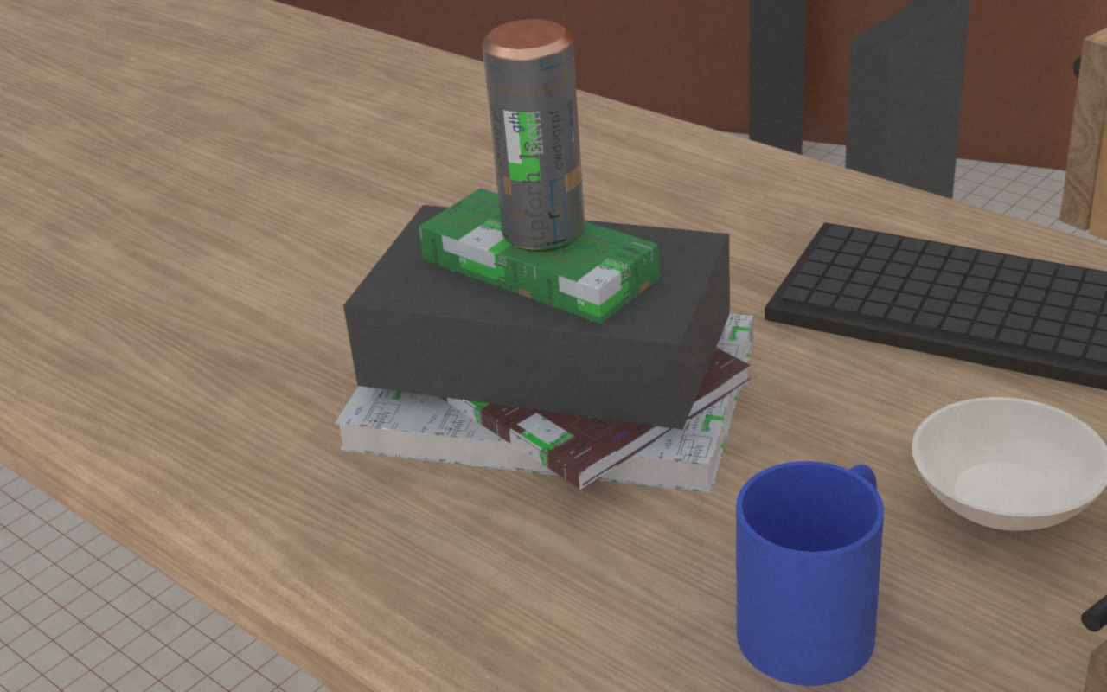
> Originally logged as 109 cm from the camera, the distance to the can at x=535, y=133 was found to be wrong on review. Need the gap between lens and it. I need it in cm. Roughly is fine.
87
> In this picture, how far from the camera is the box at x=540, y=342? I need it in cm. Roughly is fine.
90
